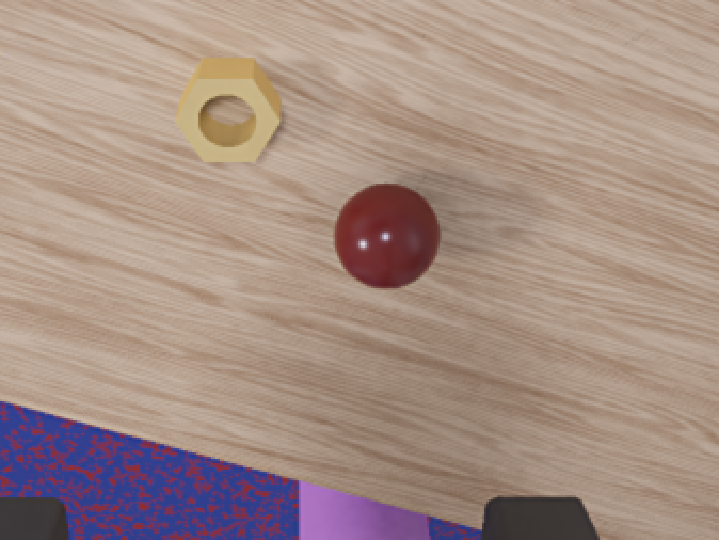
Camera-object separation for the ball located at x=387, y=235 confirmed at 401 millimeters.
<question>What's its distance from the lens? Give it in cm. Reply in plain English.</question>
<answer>Measured from the camera, the ball located at x=387, y=235 is 40.1 centimetres away.</answer>
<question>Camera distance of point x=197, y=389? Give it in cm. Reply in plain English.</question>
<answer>Point x=197, y=389 has a depth from the camera of 50.9 centimetres.</answer>
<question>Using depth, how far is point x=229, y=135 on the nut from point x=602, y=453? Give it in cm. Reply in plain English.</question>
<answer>The segment joining point x=229, y=135 on the nut and point x=602, y=453 has a length of 29.5 centimetres.</answer>
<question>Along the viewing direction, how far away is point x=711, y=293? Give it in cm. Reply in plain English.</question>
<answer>The distance from the camera to point x=711, y=293 is 48.5 centimetres.</answer>
